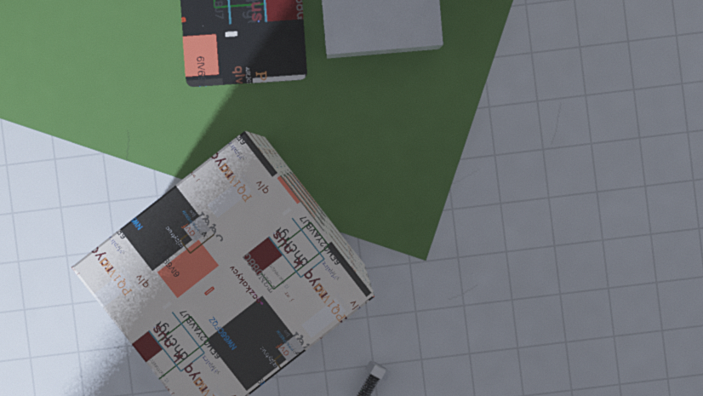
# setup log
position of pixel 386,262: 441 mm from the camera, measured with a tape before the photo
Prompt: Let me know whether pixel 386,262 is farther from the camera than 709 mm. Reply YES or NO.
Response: NO.

